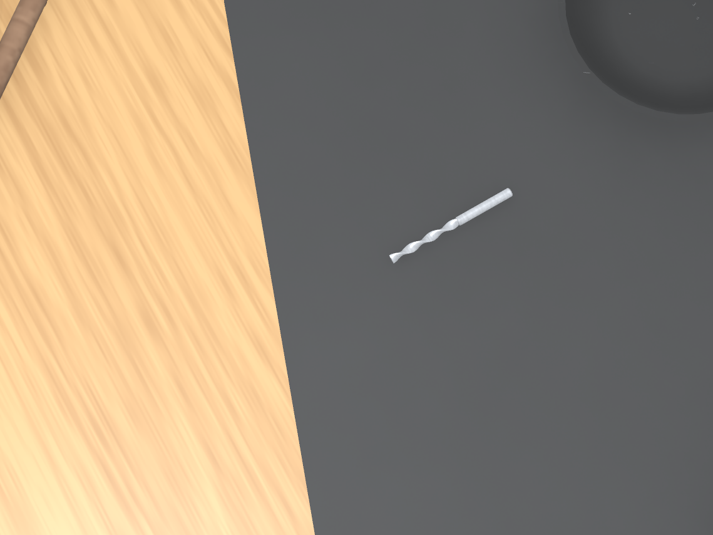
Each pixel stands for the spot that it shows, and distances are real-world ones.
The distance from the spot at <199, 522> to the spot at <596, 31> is 261 mm.
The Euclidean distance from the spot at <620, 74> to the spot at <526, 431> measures 155 mm.
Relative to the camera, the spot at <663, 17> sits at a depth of 884 mm.
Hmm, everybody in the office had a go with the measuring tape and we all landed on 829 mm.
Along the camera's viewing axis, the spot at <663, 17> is 829 mm out.
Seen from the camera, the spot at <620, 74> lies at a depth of 819 mm.
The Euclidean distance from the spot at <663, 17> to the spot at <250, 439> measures 232 mm.
